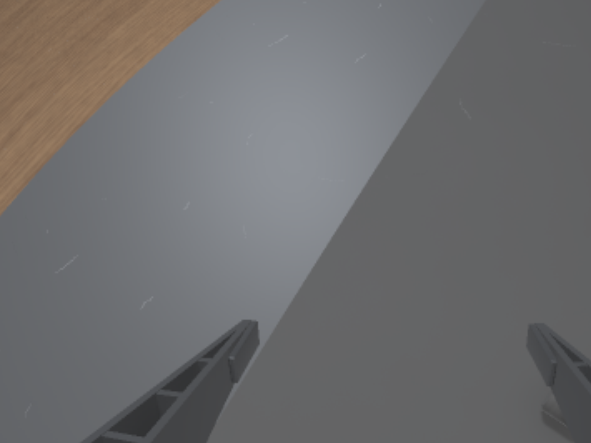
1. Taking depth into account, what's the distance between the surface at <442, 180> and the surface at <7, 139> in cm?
173
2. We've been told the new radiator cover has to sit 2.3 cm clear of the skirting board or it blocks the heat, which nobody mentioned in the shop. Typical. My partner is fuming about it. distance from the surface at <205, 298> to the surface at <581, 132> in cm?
18.4
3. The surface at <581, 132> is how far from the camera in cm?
21.1
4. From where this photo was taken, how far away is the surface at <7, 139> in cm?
155.8
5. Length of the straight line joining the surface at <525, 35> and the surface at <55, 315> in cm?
27
